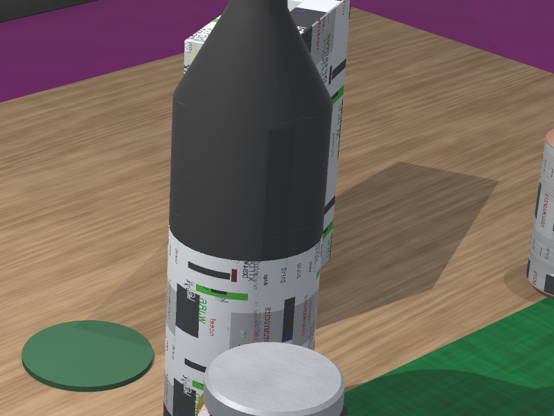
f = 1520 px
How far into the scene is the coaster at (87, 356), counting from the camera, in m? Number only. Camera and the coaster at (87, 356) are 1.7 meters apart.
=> 1.7
